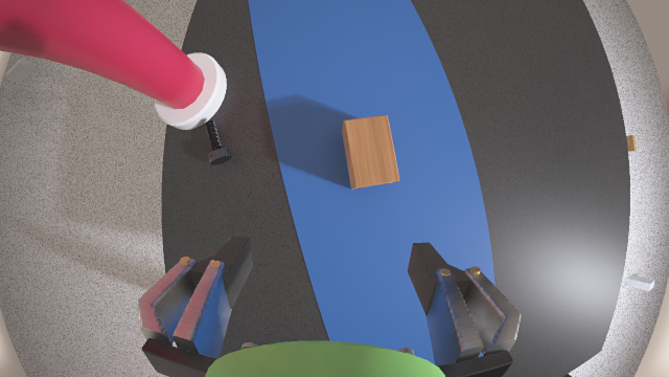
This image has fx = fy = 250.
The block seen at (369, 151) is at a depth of 0.21 meters.
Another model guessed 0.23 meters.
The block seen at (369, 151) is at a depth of 0.21 meters.
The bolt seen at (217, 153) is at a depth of 0.22 meters.
